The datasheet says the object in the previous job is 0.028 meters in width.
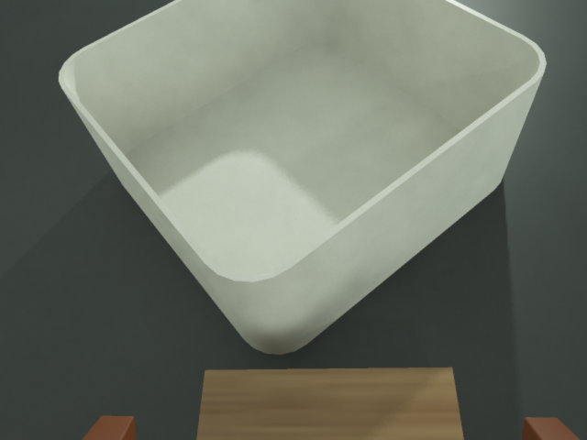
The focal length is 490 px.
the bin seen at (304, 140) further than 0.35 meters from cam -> No
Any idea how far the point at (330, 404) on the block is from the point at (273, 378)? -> 0.023 meters
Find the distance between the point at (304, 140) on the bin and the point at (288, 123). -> 0.018 meters
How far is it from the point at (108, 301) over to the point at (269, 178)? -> 0.106 meters
